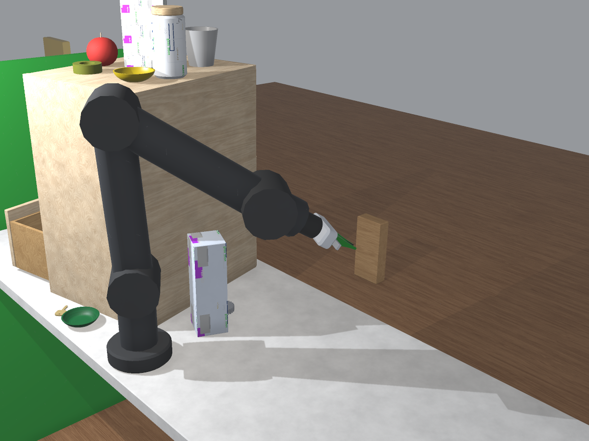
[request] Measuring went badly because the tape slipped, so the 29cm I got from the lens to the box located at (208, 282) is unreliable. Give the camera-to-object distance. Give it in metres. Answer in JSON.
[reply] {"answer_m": 1.44}
